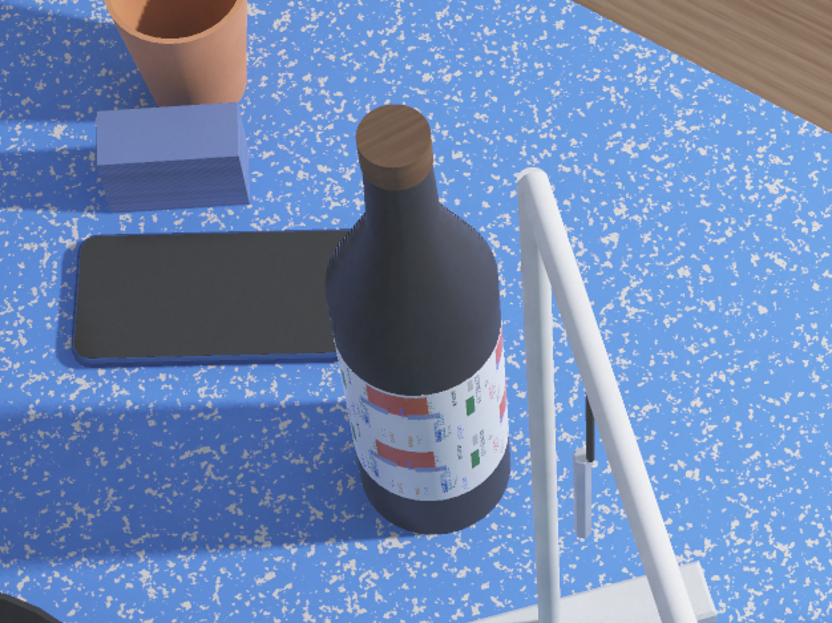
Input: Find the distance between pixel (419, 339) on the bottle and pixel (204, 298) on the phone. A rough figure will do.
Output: About 26 cm.
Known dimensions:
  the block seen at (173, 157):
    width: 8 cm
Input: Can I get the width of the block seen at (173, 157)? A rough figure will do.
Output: 8 cm.
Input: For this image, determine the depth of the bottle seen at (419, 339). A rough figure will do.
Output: About 113 cm.
